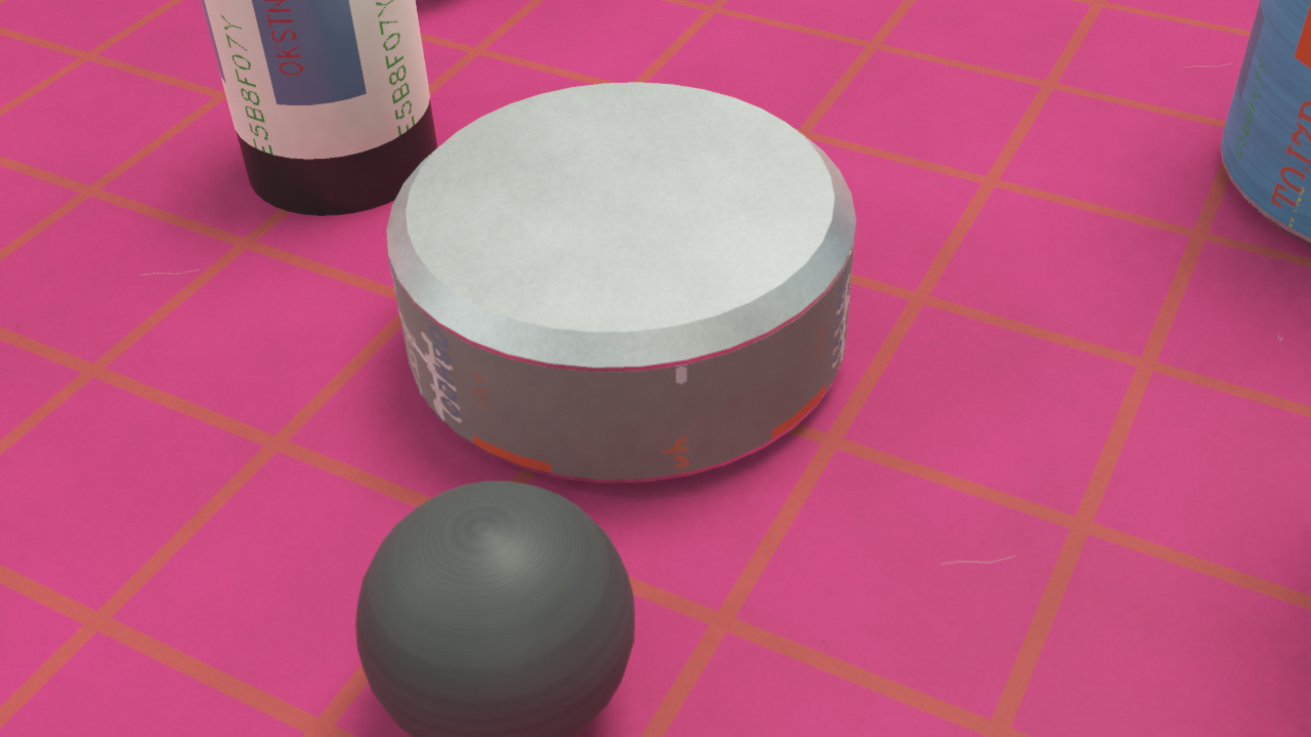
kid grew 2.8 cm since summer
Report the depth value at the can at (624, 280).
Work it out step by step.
True span ≈ 7.9 cm
Edges: (393, 282), (850, 282)
Span in the image = 850 − 393 = 457 px
Focal length ≈ 1420 px
Depth = focal length × true span ÷ span in the image = 1420 × 7.9 ÷ 457 = 24.5 cm
